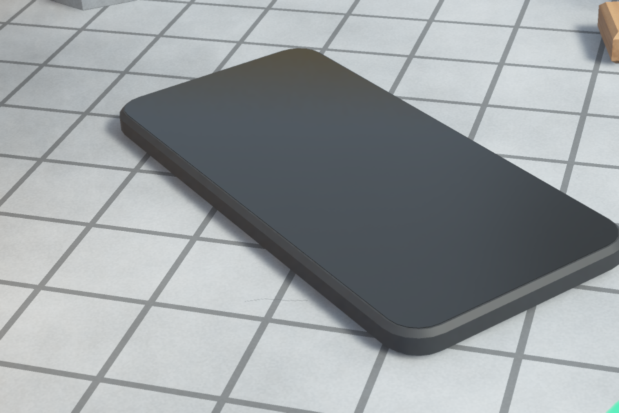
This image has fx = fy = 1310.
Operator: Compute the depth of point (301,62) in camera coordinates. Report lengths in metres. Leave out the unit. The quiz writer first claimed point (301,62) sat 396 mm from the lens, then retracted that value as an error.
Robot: 0.446
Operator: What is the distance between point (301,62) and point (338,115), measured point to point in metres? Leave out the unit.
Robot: 0.042
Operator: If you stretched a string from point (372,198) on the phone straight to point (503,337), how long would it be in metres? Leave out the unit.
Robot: 0.064
